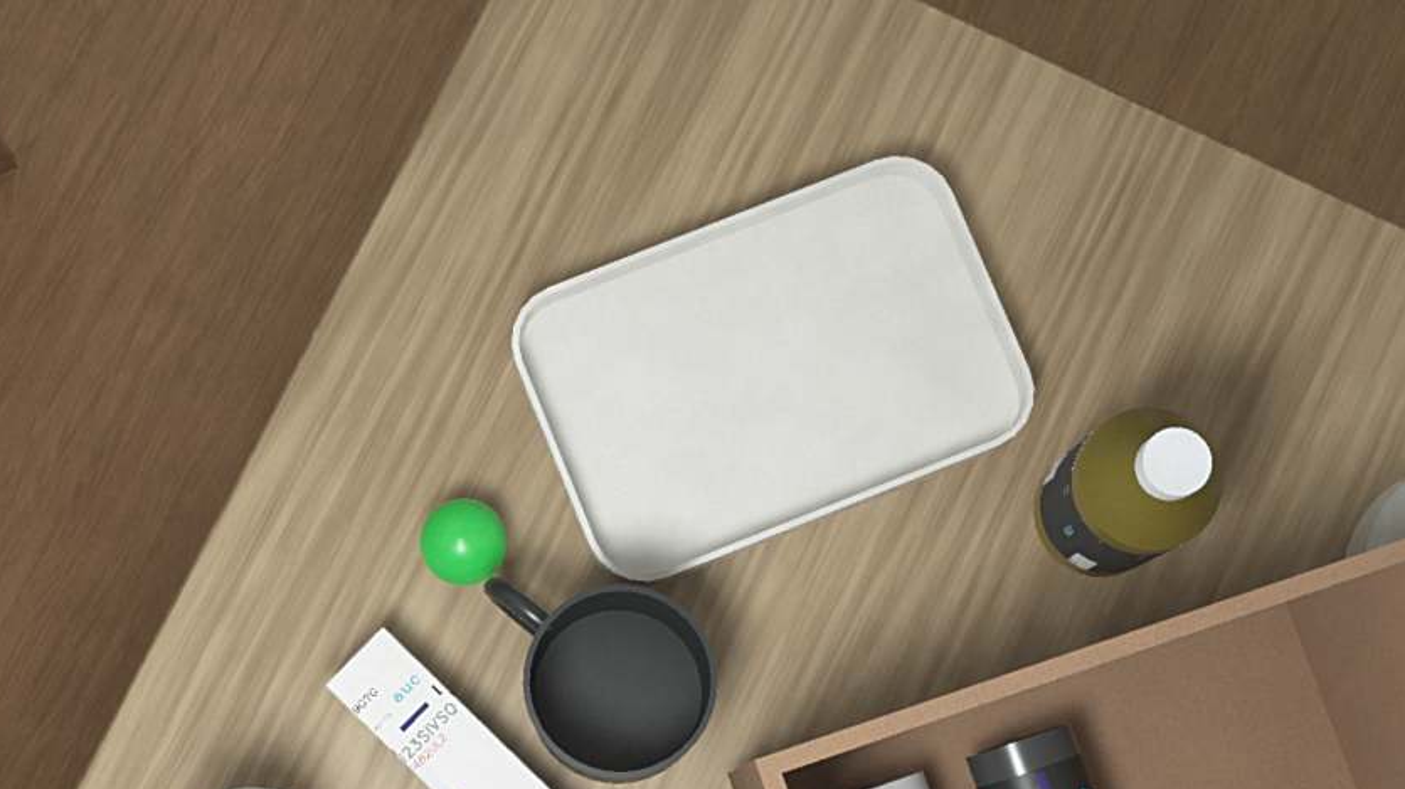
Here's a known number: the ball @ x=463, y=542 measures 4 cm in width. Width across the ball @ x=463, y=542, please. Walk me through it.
True span = 4.0 cm, as given
No estimate is needed, so the answer is 4.0 cm.
